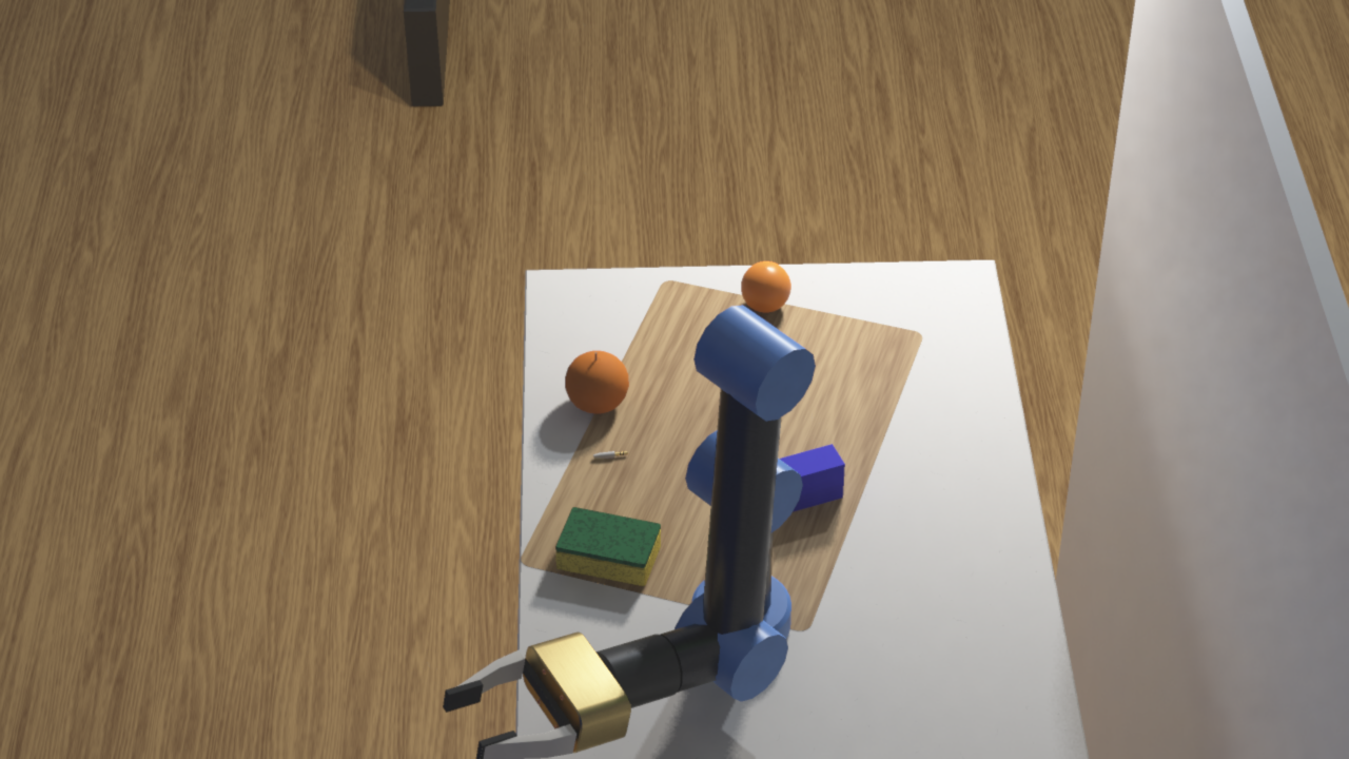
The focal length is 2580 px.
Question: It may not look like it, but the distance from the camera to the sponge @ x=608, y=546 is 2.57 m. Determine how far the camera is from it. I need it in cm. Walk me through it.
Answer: Distance from the camera = 257.0 cm (your figure)
So the depth is 257.0 cm.
